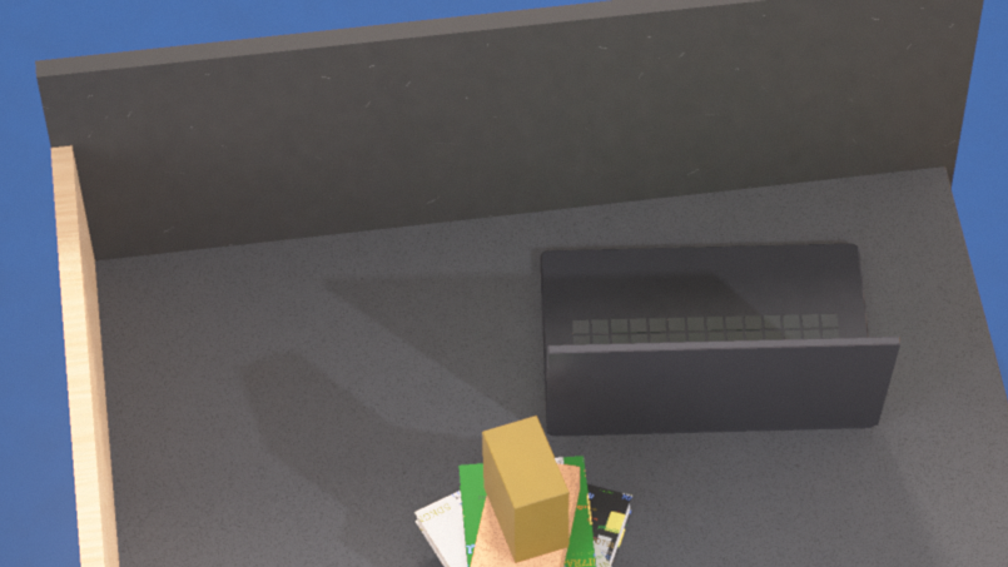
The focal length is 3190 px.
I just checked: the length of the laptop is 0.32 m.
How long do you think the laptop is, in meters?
0.32 m
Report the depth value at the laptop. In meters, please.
3.15 m
